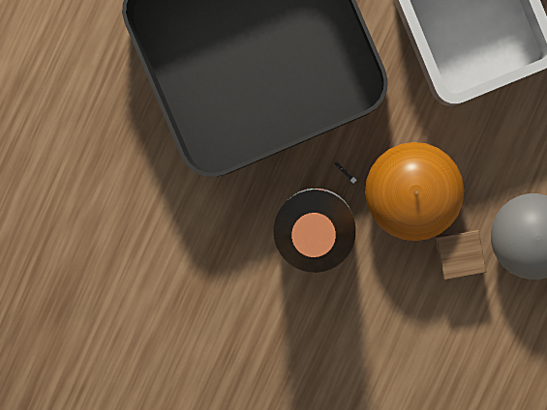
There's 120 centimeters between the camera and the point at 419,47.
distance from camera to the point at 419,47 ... 120 centimeters.
